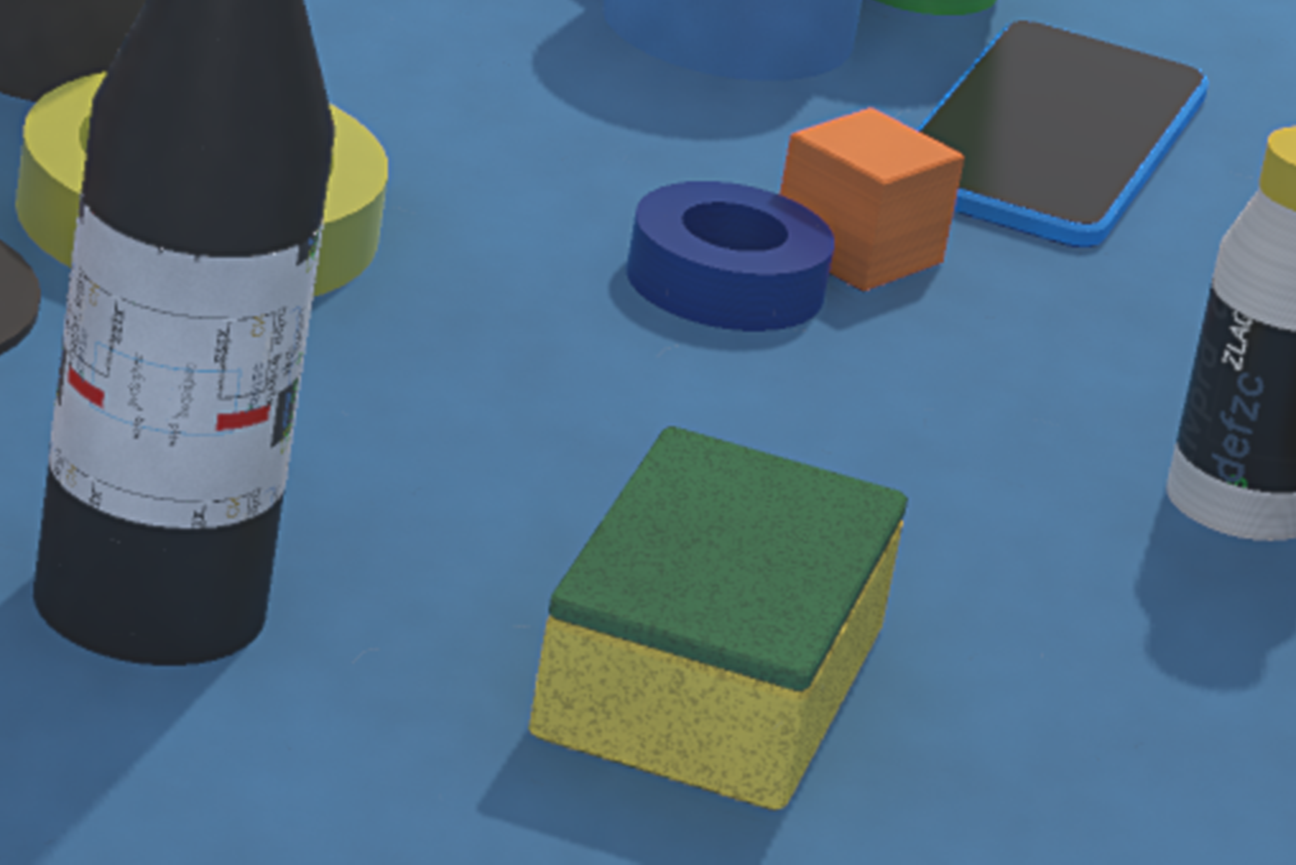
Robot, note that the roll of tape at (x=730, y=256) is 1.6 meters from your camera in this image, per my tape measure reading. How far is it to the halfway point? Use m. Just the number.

0.8

